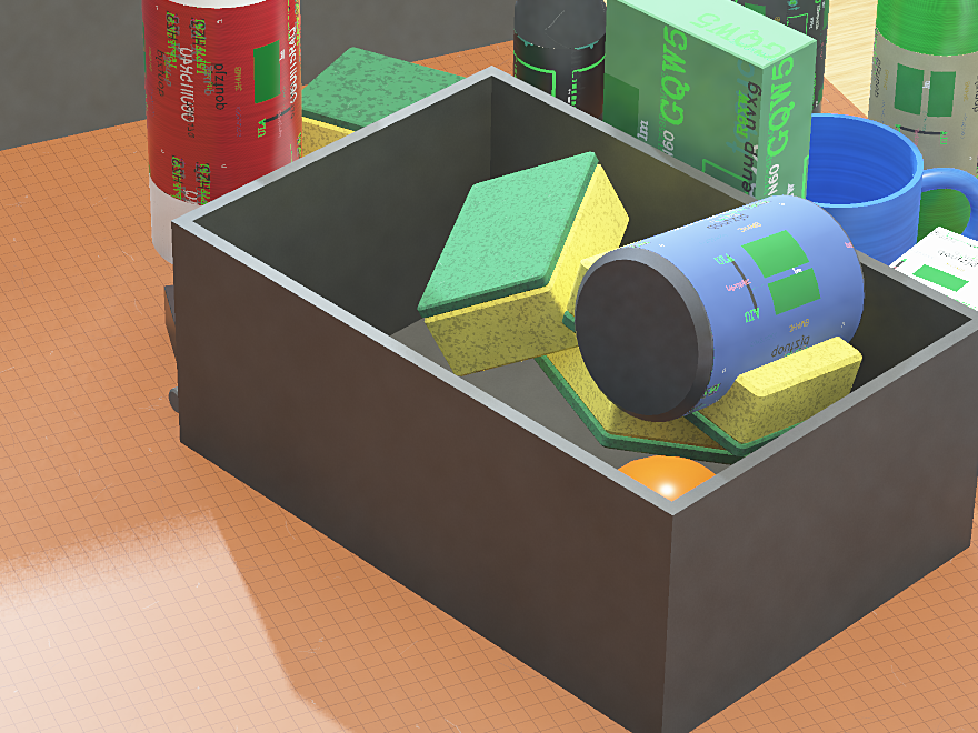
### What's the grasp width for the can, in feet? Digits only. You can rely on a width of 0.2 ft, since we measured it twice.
0.2

